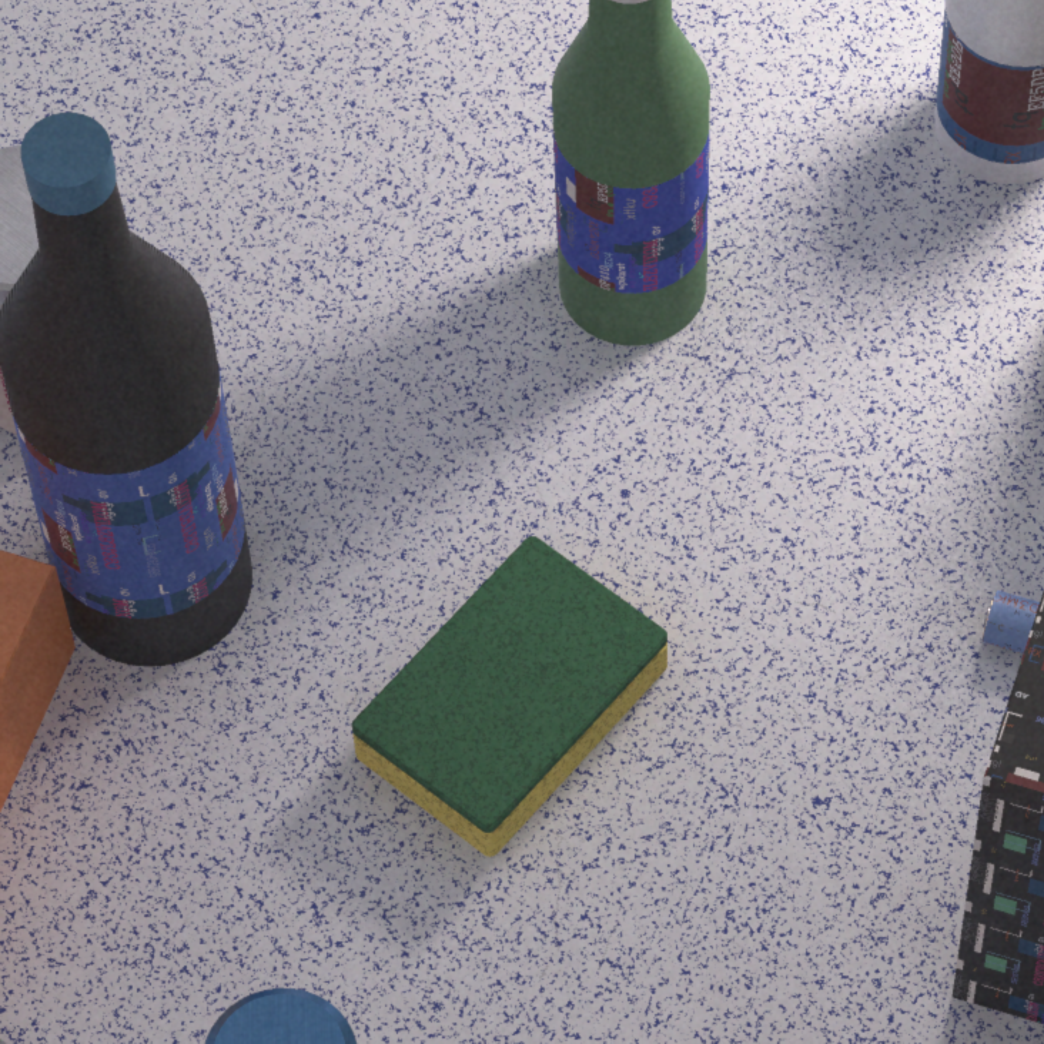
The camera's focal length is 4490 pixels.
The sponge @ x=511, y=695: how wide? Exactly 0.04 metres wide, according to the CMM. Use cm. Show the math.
True span ≈ 4.0 cm (from the question)
So the width is 4.0 cm.
